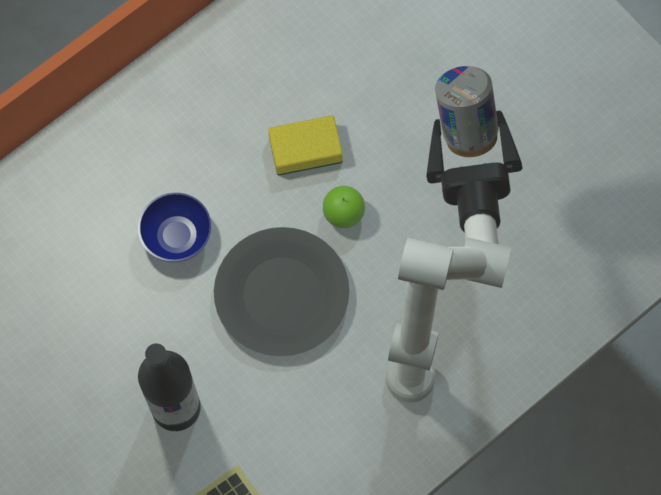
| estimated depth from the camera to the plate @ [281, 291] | 9.6 feet |
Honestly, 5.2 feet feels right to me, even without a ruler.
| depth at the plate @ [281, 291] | 9.6 feet |
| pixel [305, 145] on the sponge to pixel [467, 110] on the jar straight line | 1.2 feet |
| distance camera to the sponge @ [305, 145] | 9.8 feet |
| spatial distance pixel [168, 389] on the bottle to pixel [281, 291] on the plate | 1.1 feet |
